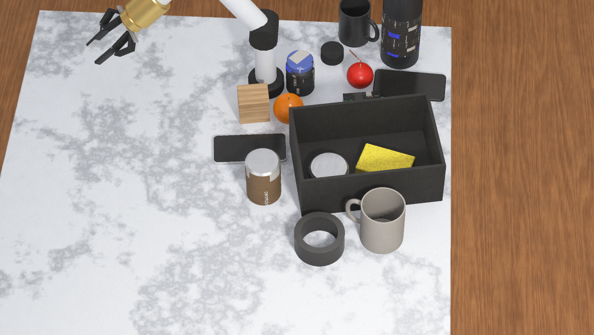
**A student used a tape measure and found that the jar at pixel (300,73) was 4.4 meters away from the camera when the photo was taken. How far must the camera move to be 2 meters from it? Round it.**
That comes to 2.4 meters.

